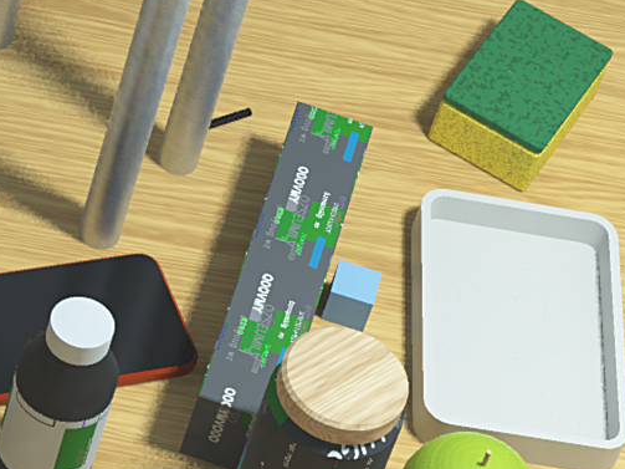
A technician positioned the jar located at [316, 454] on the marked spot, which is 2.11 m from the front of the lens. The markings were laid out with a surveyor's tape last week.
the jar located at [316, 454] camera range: 2.11 m
